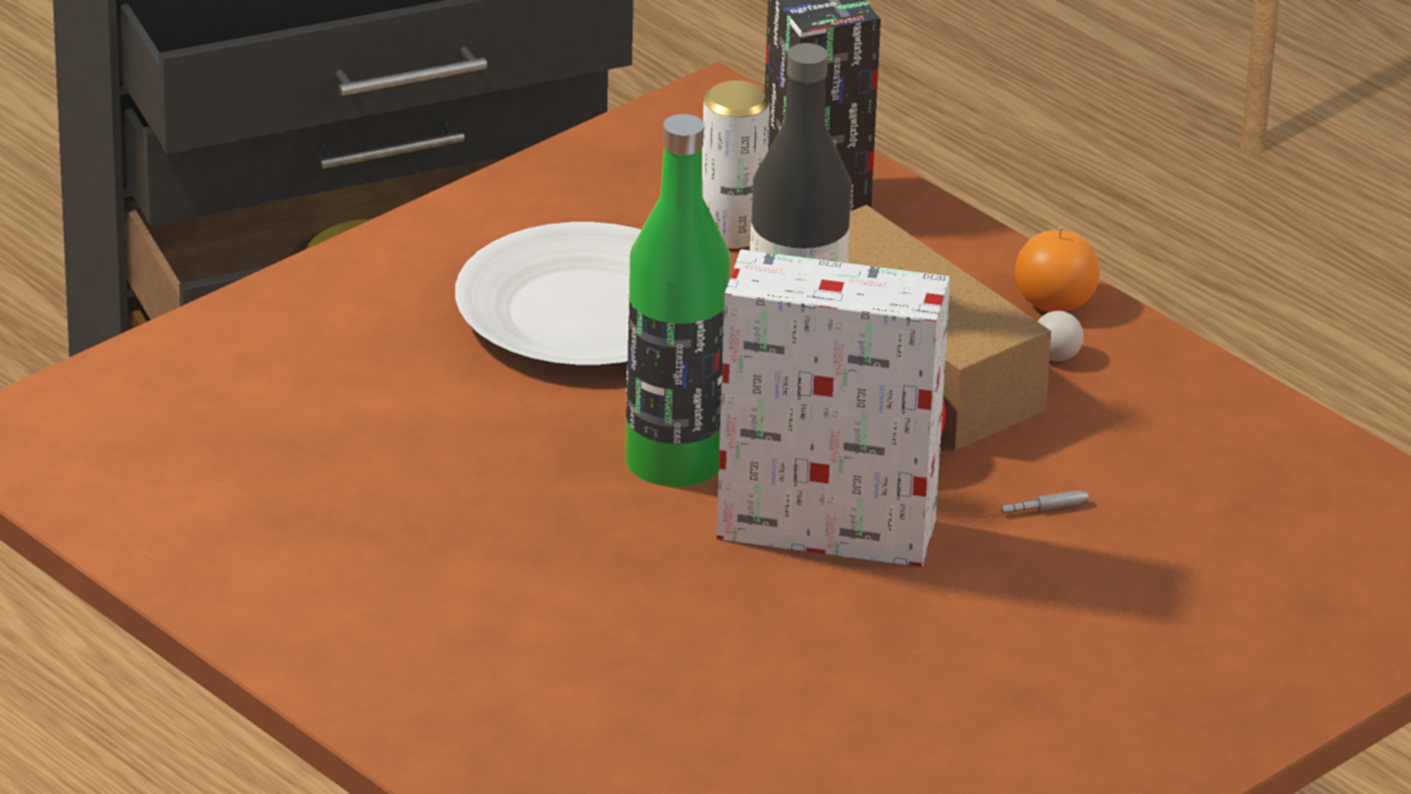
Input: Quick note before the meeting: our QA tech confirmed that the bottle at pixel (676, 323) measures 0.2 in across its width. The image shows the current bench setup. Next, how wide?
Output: About 0.2 ft, going by the photo. Is 0.2 in a typo?
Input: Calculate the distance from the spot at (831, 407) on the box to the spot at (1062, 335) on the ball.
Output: roughly 1.1 ft
